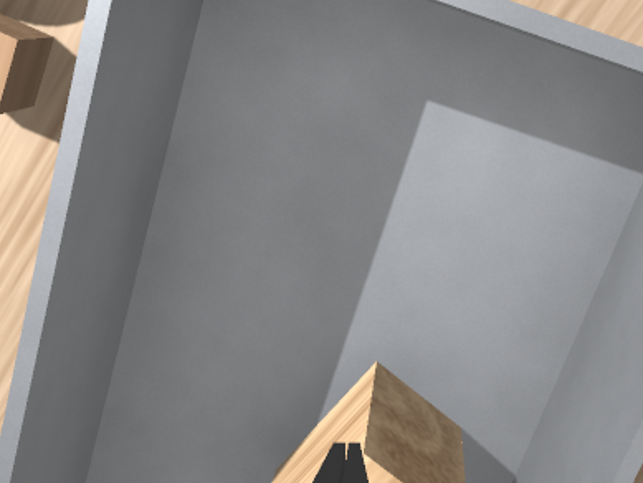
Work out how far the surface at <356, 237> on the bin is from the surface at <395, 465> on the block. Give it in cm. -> 8.1 cm
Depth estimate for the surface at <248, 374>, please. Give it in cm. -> 29.7 cm
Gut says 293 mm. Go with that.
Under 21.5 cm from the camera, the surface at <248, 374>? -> no
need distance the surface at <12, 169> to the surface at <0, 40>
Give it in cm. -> 5.3 cm
